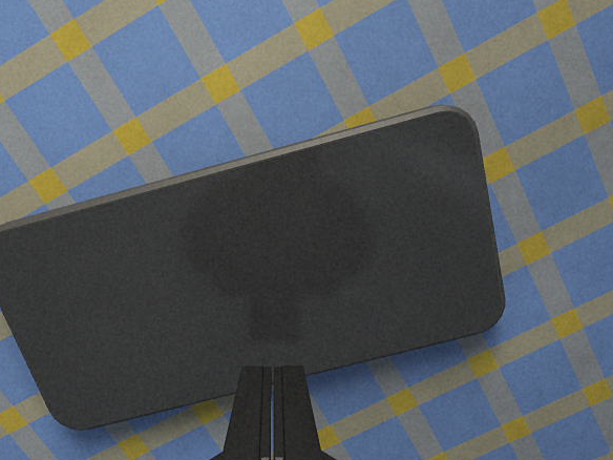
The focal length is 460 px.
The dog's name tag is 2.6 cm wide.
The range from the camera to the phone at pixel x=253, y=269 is 14.5 cm.
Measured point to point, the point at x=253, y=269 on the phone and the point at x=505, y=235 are 8.4 cm apart.
